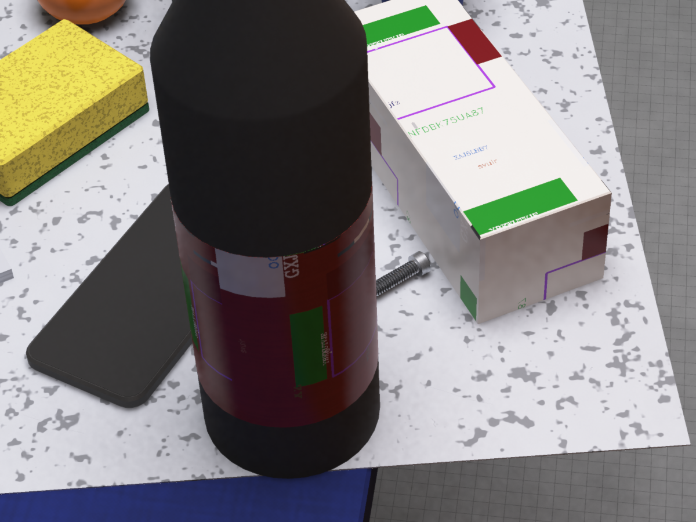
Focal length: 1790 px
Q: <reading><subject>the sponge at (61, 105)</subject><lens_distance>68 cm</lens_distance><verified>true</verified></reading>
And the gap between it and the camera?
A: The camera is 68 cm from the sponge at (61, 105).
